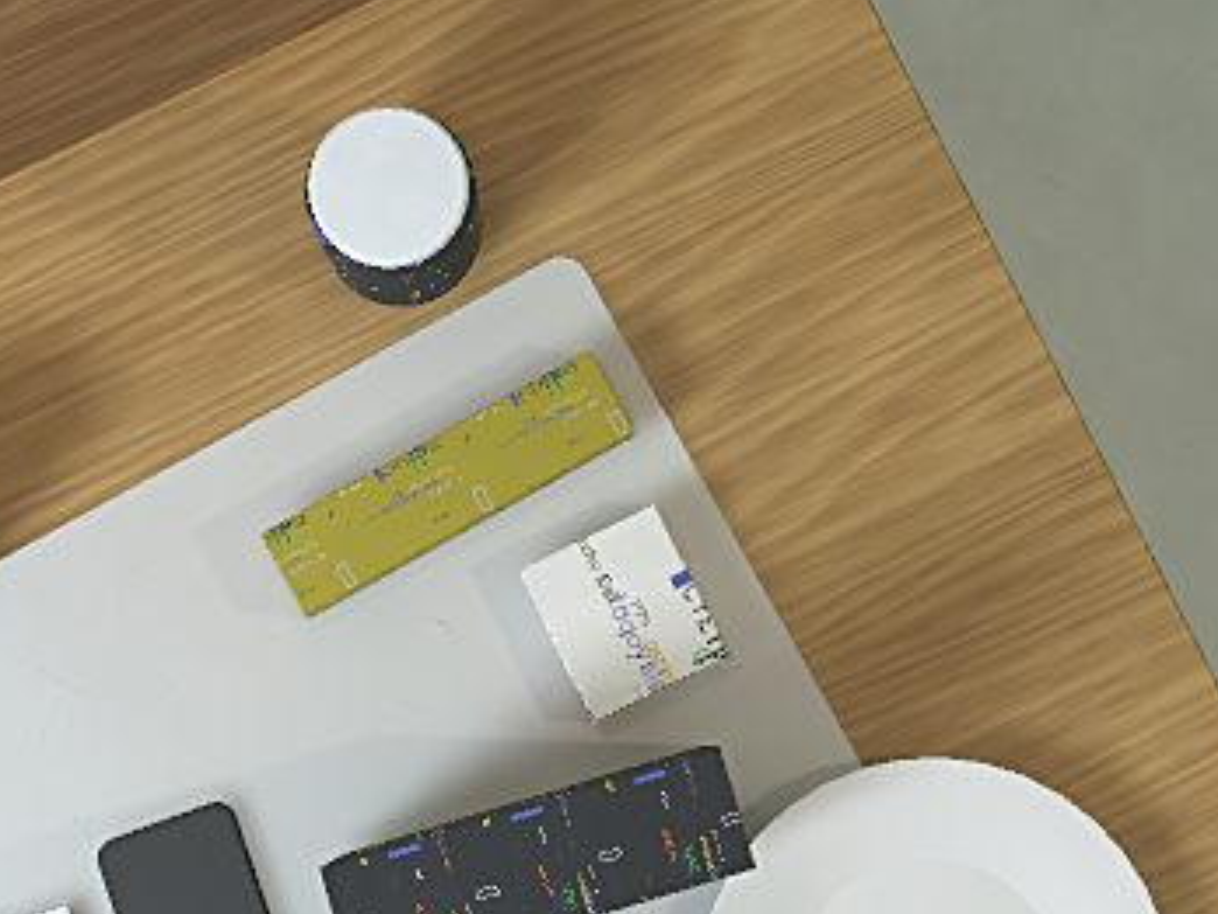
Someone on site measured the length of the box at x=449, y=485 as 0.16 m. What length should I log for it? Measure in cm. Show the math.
Real size = 16.0 cm (given)
There's nothing to calculate: the length is 16.0 cm.
